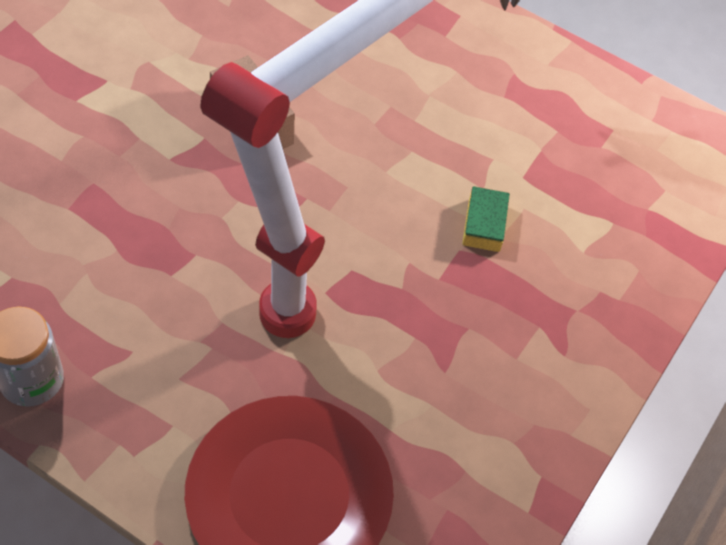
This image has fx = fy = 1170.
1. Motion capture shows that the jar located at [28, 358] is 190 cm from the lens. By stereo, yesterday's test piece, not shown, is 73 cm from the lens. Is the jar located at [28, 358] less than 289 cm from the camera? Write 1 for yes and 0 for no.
1
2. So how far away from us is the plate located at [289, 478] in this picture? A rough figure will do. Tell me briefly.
The camera is 199 cm from the plate located at [289, 478].
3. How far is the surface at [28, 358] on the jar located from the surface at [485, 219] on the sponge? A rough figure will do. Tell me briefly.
Straight line: 90 cm.
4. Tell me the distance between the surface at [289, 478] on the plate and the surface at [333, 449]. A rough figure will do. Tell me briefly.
It comes to 9 cm.
